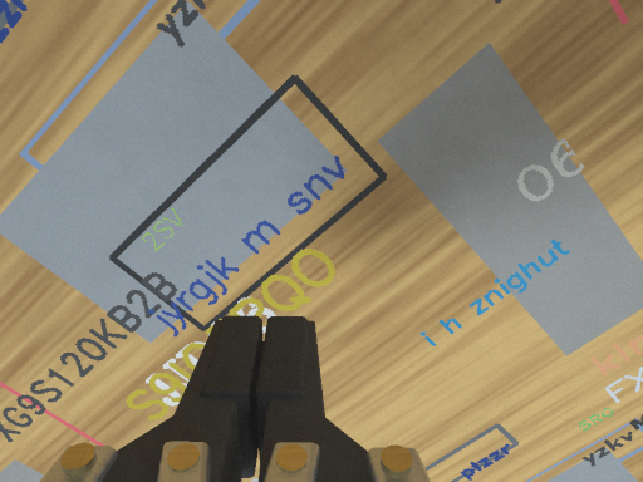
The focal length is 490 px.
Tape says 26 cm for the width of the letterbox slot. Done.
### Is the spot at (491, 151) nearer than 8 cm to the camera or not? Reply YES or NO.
NO

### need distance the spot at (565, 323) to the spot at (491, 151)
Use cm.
6

